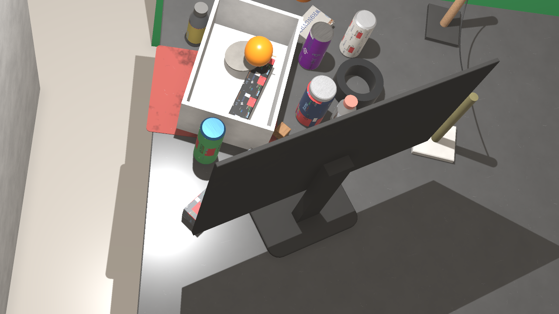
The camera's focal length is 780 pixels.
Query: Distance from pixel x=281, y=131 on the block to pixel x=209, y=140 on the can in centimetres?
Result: 21 cm.
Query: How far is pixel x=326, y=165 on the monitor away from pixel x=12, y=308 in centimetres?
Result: 122 cm.
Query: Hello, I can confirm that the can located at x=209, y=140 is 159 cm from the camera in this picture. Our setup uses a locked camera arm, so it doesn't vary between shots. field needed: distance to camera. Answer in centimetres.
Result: 159 cm.
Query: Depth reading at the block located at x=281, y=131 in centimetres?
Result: 174 cm.
